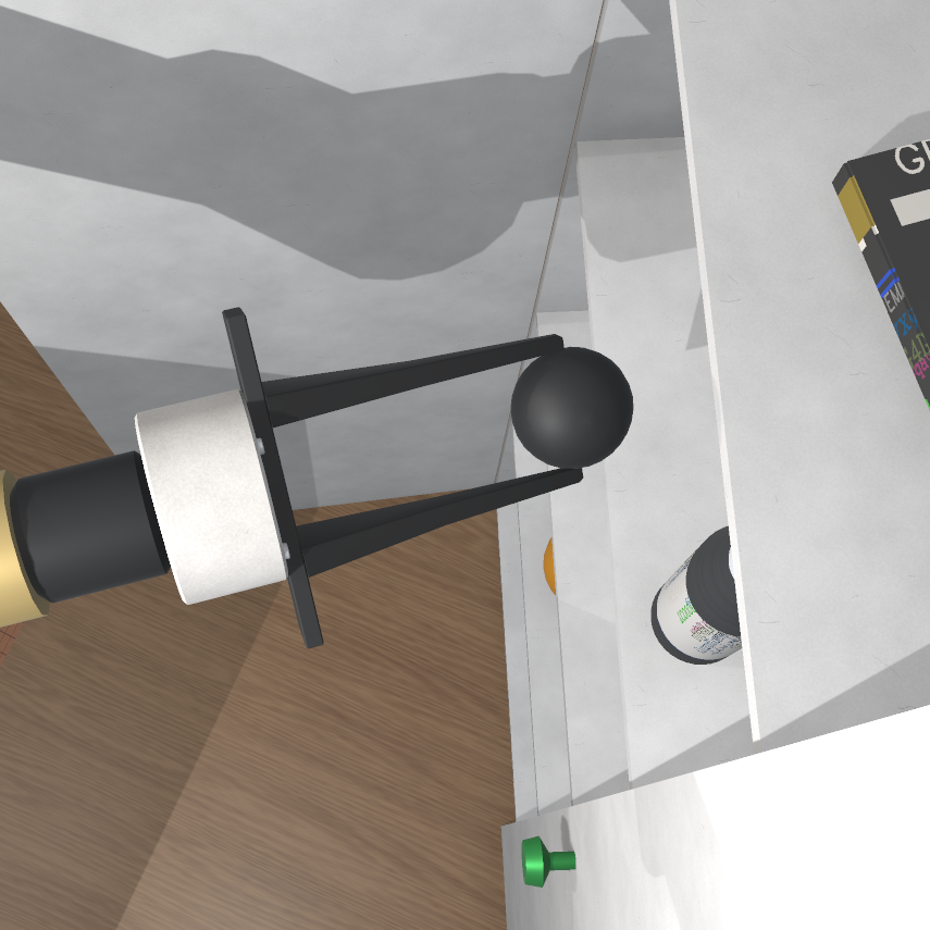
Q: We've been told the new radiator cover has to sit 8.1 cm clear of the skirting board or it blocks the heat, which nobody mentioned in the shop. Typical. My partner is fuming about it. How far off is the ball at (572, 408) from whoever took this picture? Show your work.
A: Physical span ~ 3.9 cm
Opposite edges: (514, 428), (630, 388)
Span in pixels = sqrt((630 - 514)**2 + (428 - 388)**2) = 123 px
Focal length ~ 1180 px
Distance = focal length * physical span / span in pixels = 1180 * 3.9 / 123 = 37.4 cm
